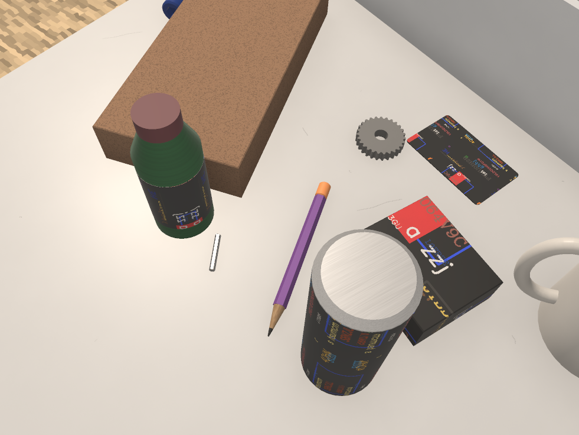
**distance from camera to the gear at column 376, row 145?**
44cm

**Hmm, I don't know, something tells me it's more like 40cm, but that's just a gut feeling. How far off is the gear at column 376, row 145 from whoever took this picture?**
44cm

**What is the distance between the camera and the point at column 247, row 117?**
41cm

